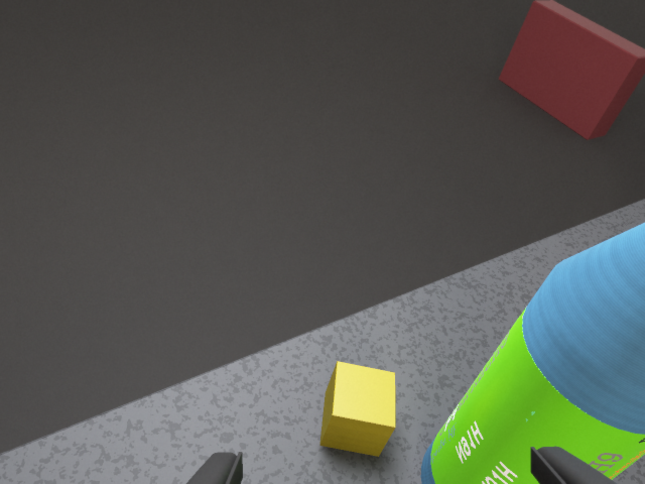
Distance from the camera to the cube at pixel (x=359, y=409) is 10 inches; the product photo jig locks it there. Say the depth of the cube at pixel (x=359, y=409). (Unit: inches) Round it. The answer is 10 inches.
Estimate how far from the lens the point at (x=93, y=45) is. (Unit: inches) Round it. The depth is 72 inches.
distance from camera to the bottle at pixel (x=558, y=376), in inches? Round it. The camera is 7 inches from the bottle at pixel (x=558, y=376).
